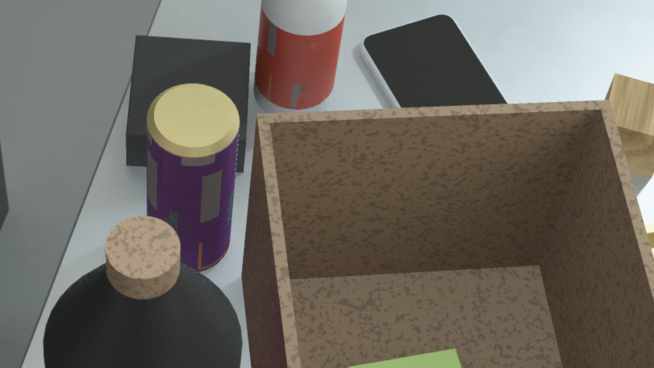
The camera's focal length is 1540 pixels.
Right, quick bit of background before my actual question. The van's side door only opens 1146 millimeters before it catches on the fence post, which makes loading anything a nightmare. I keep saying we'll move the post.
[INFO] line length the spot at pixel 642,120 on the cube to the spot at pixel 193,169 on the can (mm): 323
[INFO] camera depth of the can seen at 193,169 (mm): 880
